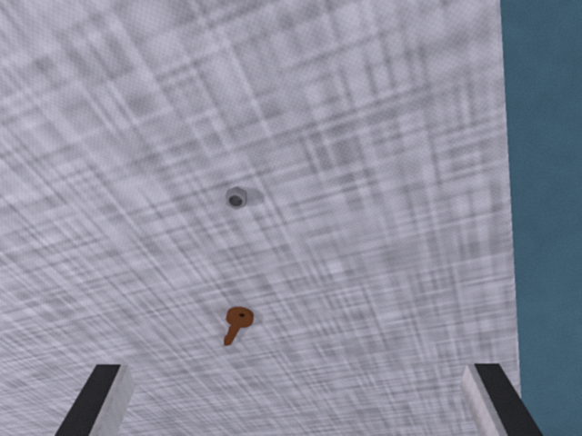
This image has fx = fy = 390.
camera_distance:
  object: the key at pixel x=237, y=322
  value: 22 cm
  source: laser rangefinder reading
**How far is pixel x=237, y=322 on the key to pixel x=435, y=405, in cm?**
16.1 cm.

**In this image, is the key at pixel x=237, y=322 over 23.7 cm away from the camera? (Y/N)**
N.

